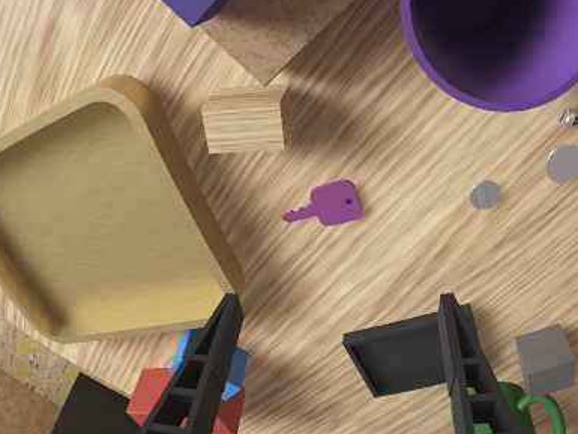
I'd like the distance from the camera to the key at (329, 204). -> 10 in.
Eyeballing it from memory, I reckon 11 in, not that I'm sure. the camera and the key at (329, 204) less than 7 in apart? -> No.
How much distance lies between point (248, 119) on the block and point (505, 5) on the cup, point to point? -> 5 in.
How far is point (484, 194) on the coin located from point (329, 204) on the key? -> 4 in.
